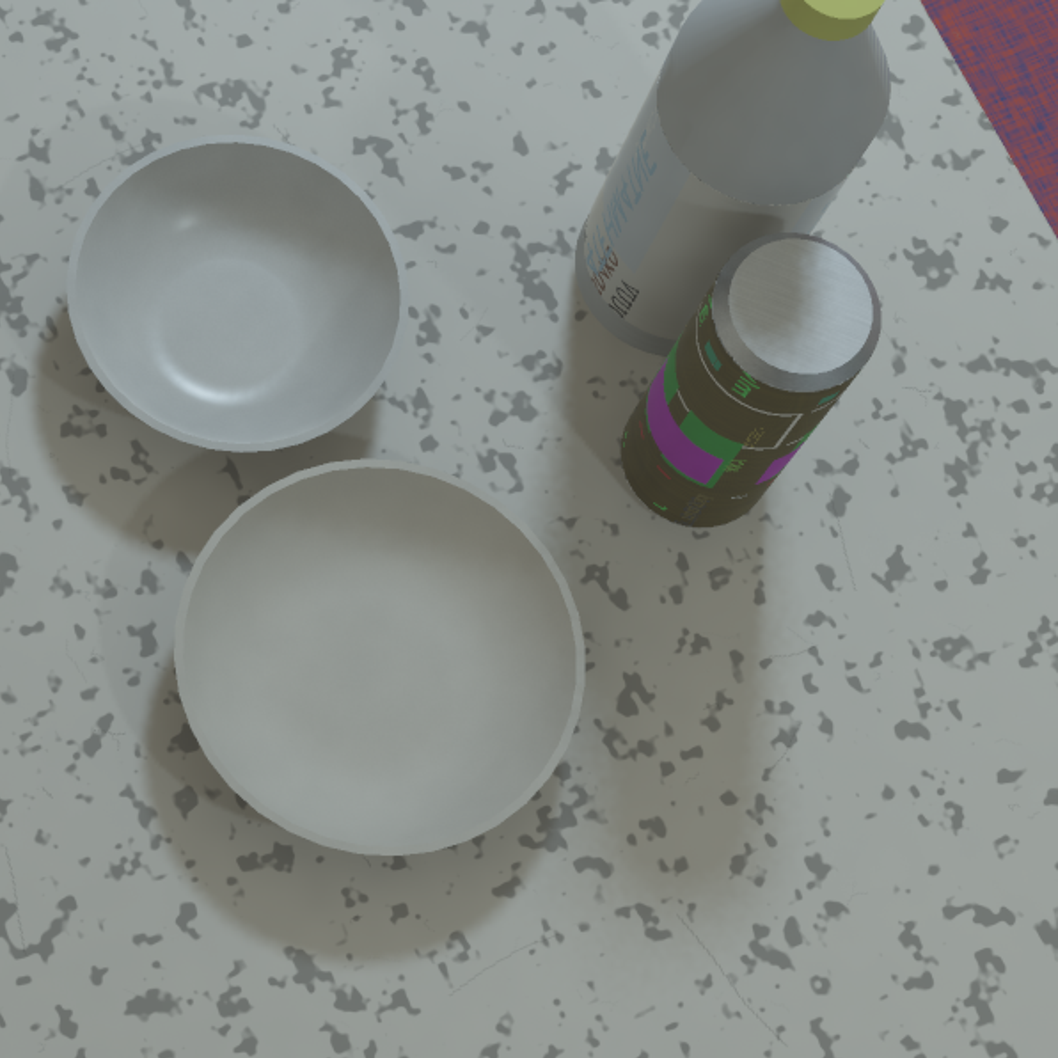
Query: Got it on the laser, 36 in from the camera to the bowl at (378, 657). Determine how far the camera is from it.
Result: 36 in
